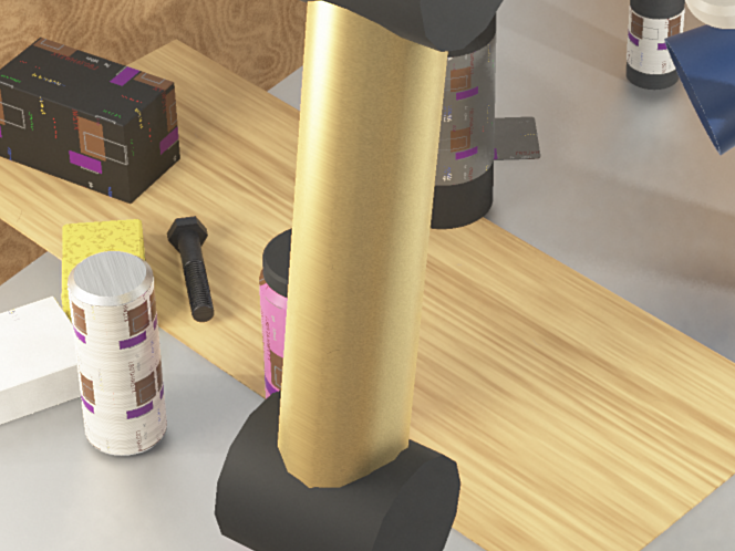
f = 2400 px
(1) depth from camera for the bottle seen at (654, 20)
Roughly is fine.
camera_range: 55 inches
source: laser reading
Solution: 55 inches
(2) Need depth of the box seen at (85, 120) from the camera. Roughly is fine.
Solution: 52 inches
